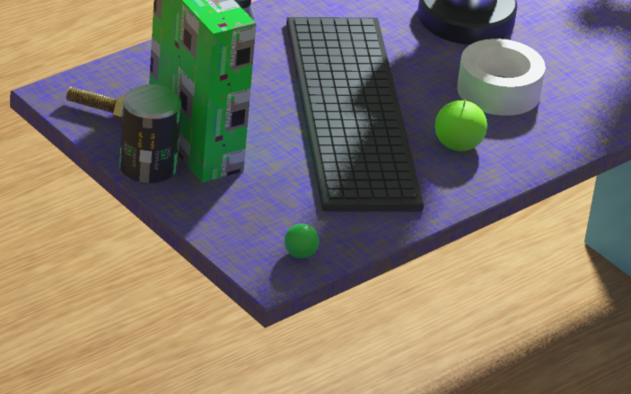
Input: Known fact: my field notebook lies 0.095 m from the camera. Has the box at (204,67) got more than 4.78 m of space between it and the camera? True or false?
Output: false
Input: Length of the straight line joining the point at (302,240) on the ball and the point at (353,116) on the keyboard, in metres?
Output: 0.31 m
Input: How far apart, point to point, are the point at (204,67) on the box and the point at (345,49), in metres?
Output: 0.38 m
